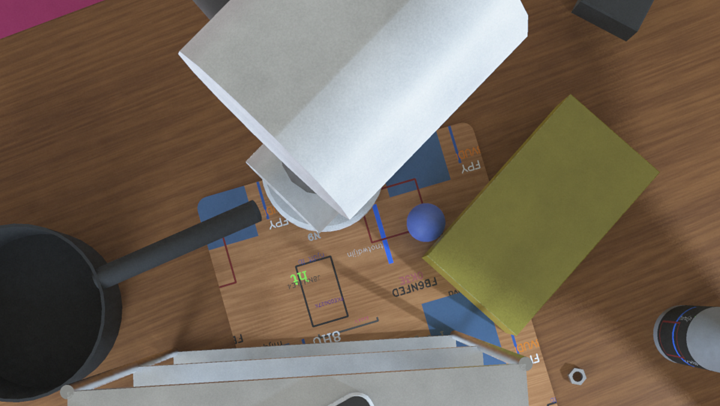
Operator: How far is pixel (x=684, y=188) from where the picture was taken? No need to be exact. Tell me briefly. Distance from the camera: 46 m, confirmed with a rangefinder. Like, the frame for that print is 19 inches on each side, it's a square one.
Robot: It looks closer to 46 inches, so I'd double-check that 46 m.
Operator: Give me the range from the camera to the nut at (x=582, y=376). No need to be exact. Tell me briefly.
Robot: Approximately 45 inches.
